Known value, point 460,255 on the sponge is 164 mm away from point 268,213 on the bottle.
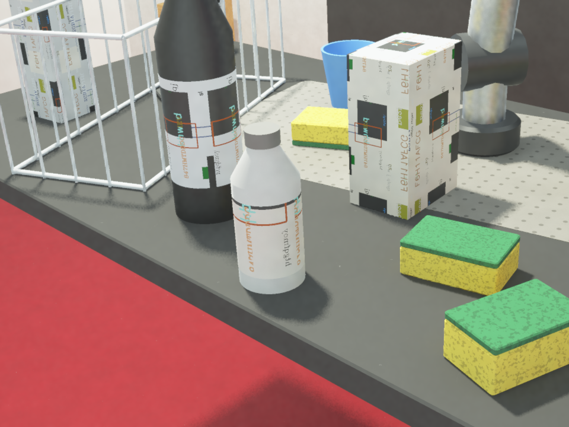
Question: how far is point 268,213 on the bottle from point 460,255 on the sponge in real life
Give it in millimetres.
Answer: It's 164 mm.

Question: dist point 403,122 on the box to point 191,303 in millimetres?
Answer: 261 mm

